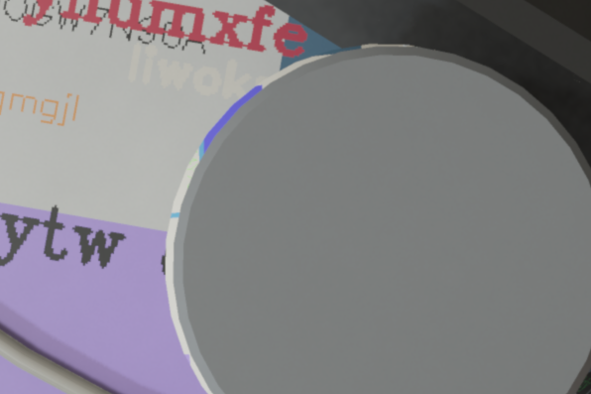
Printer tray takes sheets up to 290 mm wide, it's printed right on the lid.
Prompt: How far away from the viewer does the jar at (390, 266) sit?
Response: Its depth is about 190 mm.

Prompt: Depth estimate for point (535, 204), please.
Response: I'd estimate 191 mm.

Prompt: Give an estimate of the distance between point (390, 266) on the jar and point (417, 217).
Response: Estimated: 10 mm.

